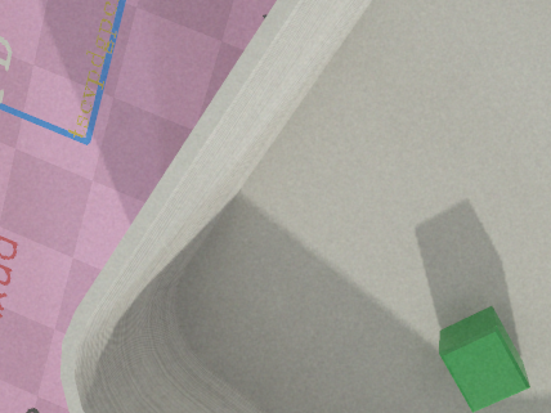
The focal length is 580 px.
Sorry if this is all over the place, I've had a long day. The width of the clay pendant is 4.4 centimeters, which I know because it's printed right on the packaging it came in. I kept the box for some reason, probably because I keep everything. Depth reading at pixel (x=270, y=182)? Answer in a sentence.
In camera coordinates, pixel (x=270, y=182) has a depth of 23.8 centimeters.

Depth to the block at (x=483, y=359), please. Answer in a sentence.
Seen from the camera, the block at (x=483, y=359) lies at a depth of 19.7 centimeters.

